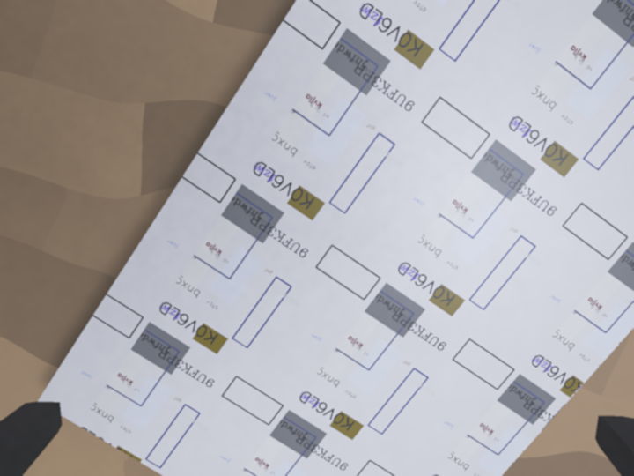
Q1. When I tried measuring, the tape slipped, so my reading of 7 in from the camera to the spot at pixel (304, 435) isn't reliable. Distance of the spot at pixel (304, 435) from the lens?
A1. 8 in, roughly.

